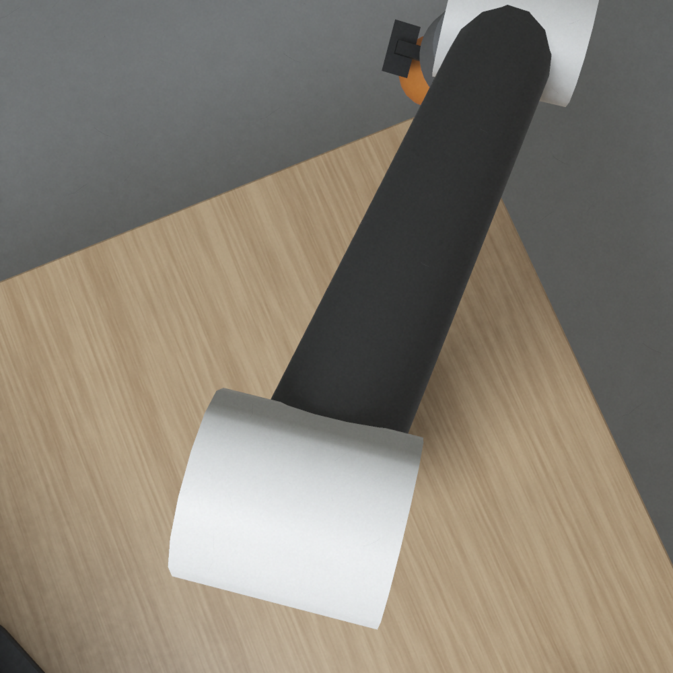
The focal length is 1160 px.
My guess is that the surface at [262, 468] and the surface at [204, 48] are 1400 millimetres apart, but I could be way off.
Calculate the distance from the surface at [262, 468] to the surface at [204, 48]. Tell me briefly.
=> From the surface at [262, 468] to the surface at [204, 48] it is 1663 millimetres.
